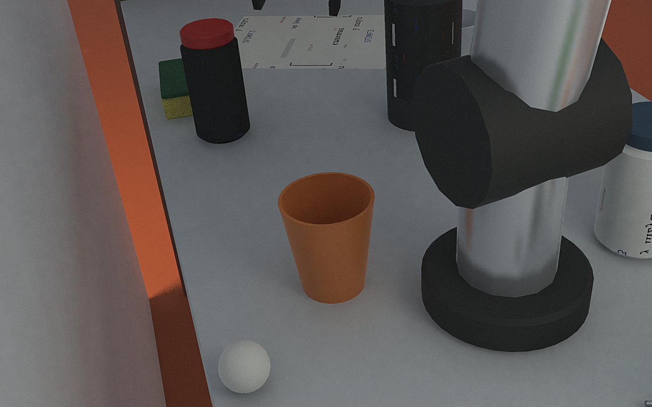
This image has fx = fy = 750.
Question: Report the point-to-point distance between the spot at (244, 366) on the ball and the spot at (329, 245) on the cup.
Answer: 4.7 in

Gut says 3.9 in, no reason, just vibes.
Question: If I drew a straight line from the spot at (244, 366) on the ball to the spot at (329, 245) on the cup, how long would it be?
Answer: 4.7 in

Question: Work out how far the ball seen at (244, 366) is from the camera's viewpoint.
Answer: 21.9 in

